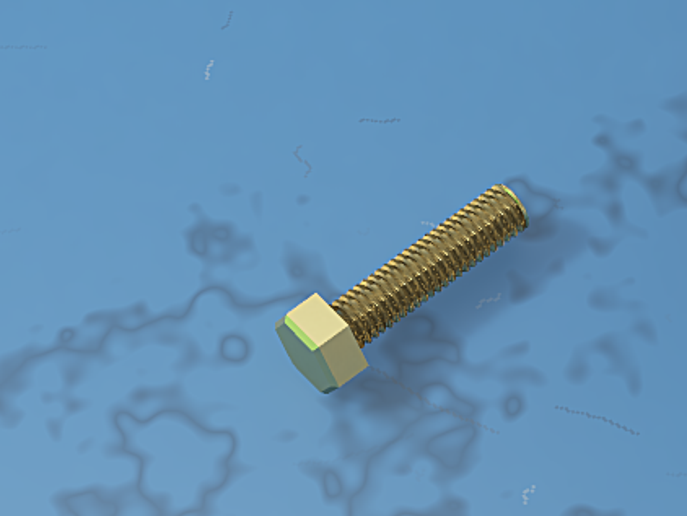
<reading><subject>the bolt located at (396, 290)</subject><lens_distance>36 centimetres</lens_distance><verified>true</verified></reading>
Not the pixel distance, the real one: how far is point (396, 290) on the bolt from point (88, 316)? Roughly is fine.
~4 centimetres.
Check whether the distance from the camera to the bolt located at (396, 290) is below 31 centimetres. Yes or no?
No.
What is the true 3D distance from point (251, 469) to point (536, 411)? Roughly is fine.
~4 centimetres.
